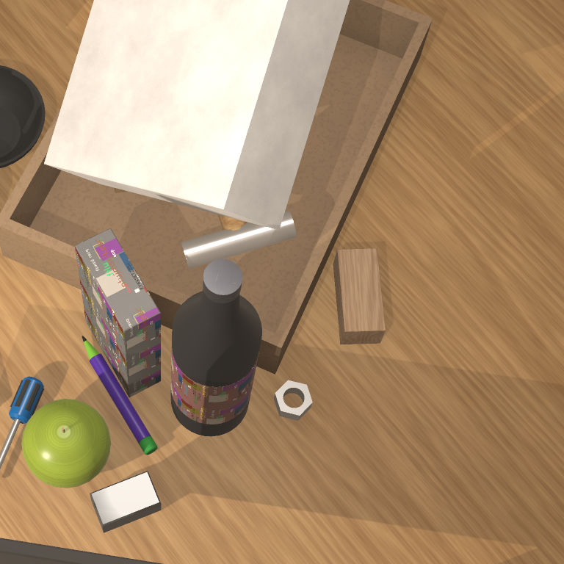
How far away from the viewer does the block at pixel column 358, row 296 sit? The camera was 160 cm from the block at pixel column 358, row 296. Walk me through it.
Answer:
Depth = 160.0 cm (given)
So the depth is 160.0 cm.
